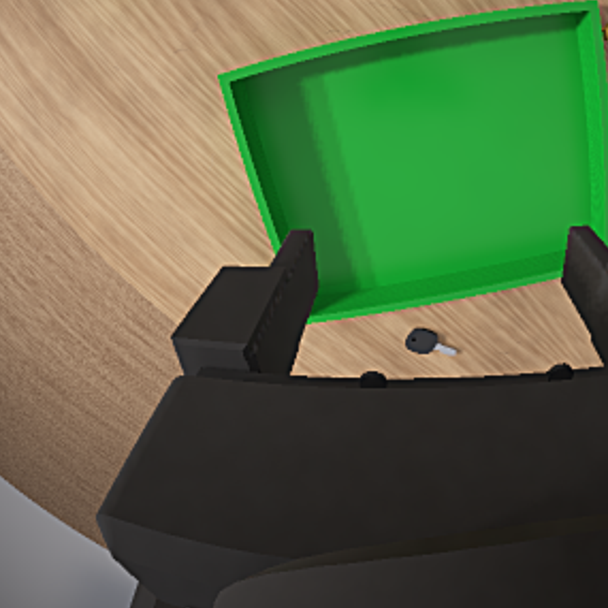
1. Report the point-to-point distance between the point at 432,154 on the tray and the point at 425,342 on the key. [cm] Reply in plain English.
Around 15.8cm, point to point.
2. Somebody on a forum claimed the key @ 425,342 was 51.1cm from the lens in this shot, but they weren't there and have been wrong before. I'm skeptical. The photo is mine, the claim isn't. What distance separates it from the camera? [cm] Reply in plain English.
35.3cm, roughly.
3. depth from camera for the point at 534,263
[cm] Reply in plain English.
About 28.4cm.
